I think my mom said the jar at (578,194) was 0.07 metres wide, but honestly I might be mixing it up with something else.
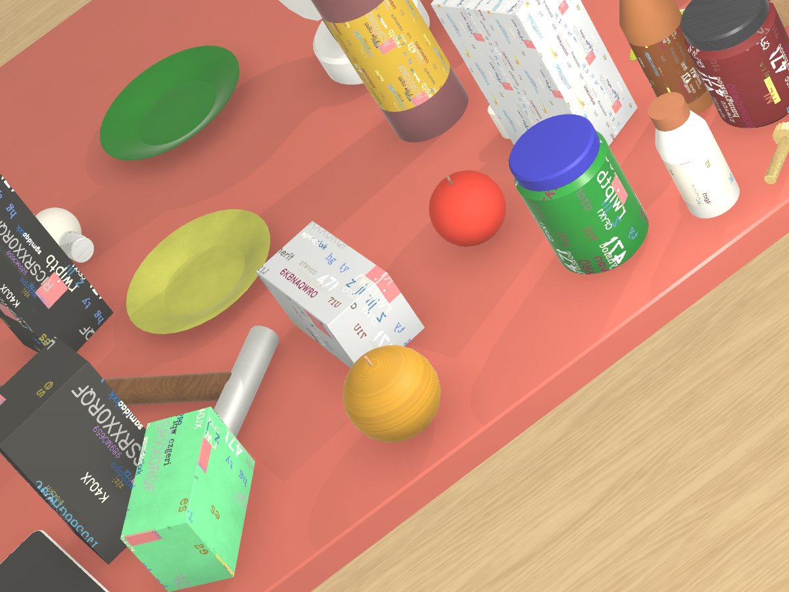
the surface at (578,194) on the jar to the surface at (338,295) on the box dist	0.22 metres
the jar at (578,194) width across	0.08 metres
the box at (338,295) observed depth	1.72 metres
